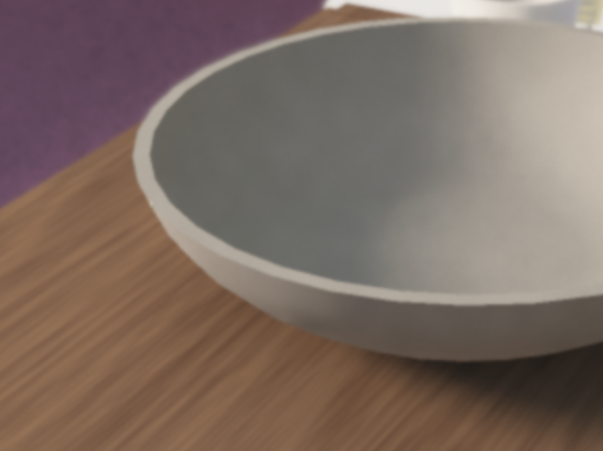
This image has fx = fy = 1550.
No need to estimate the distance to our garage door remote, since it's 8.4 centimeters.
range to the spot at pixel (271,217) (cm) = 30.8
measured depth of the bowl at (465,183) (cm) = 32.4
